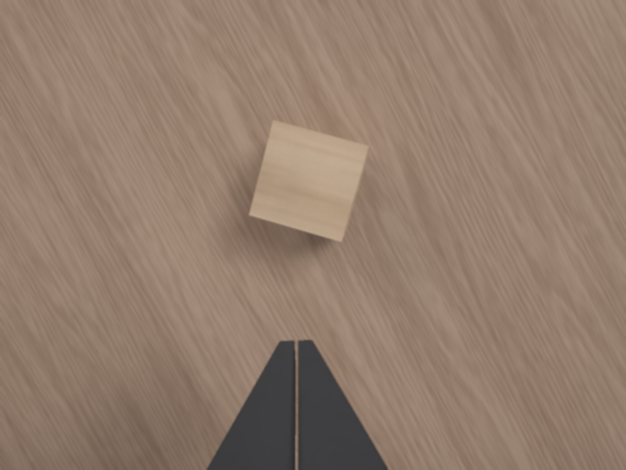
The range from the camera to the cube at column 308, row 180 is 0.18 meters.
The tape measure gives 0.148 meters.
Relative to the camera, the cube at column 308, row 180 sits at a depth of 0.148 meters.
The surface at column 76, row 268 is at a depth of 0.196 meters.
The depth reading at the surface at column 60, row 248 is 0.196 meters.
